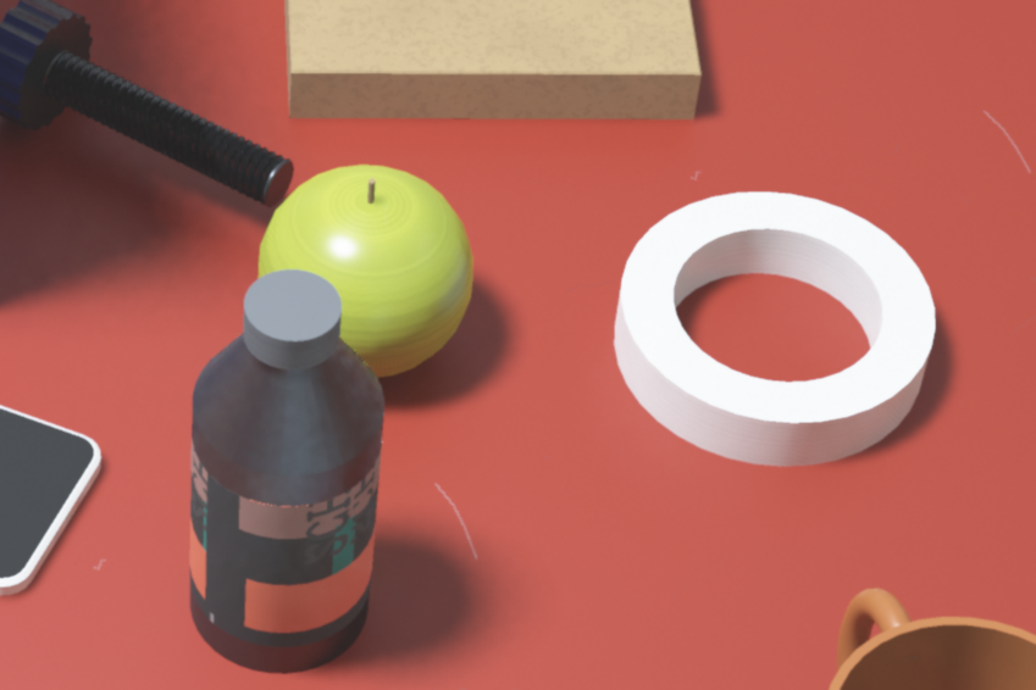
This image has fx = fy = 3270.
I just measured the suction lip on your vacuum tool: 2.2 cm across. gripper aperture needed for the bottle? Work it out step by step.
Depth ≈ 104.0 cm
Endpoints: (192, 470), (378, 473)
Size in the image = √((378 − 192)² + (473 − 470)²) = 186 px
Real size = depth × size in the image ÷ focal length = 104.0 × 186 ÷ 3270 = 5.9 cm
